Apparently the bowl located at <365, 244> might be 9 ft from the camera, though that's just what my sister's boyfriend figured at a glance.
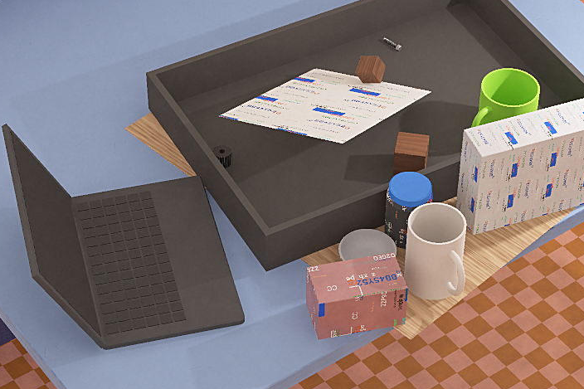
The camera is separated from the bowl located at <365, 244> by 8.3 ft.
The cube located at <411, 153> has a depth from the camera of 8.5 ft.
